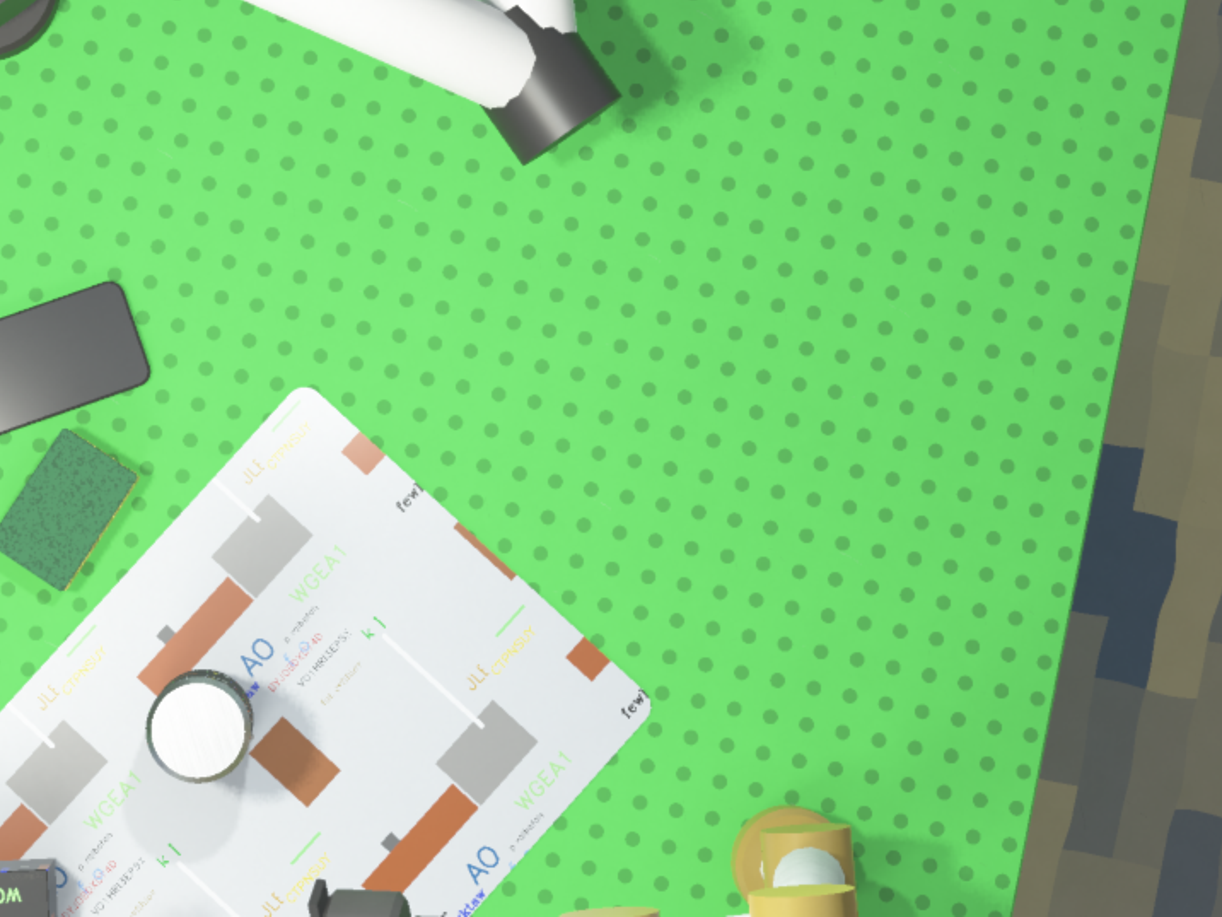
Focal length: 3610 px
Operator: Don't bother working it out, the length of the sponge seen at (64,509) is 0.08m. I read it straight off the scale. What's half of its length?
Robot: 0.04m
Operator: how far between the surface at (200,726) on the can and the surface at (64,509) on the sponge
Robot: About 0.16m
